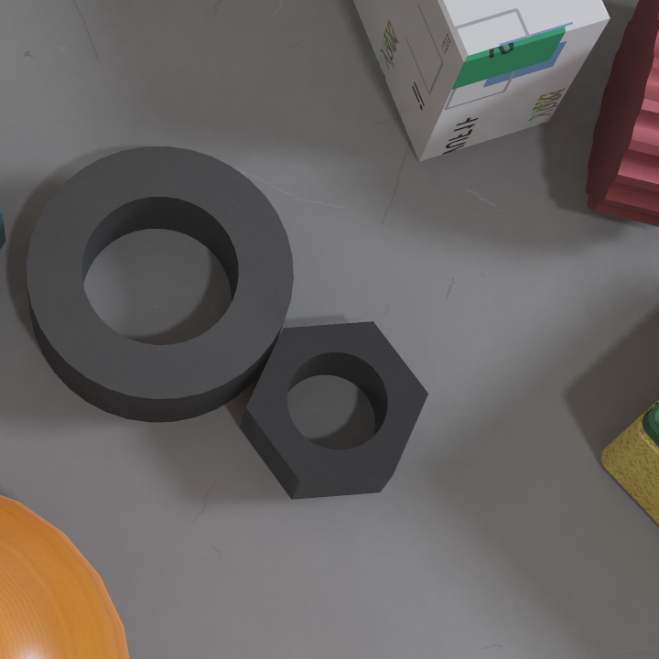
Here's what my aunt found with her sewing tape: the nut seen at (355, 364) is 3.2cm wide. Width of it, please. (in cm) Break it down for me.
Real span ≈ 3.2 cm, as given
Answer: 3.2 cm
